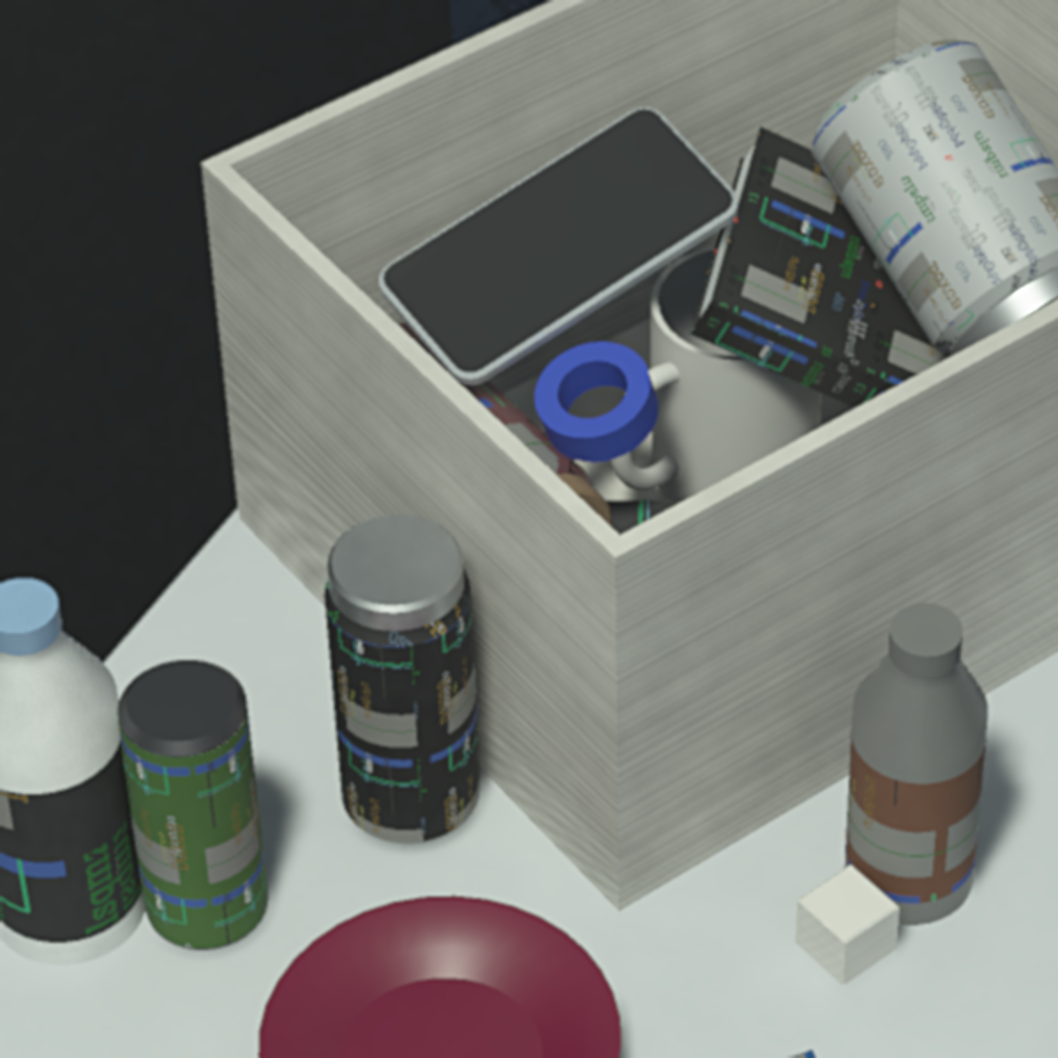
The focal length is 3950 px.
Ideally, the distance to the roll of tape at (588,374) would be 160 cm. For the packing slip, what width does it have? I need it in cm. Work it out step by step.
Depth ≈ 174.9 cm
Endpoints: (544, 423), (652, 380)
Size in the image = √((652 - 544)² + (423 - 380)²) = 116 px
Physical size = depth × size in the image / focal length = 174.9 × 116 / 3950 = 5.1 cm
